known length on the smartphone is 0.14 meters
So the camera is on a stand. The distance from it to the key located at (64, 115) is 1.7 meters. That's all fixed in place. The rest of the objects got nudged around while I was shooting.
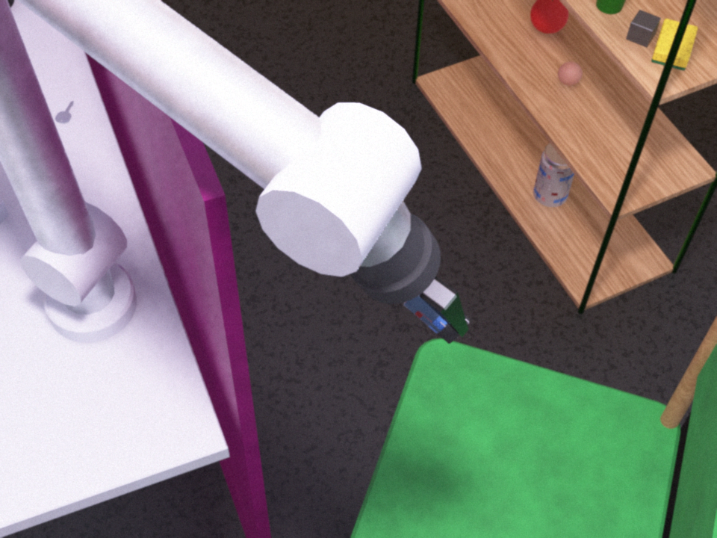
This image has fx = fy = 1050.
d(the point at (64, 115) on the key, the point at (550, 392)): 0.89 meters
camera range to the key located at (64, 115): 1.7 meters
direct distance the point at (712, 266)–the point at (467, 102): 0.7 meters
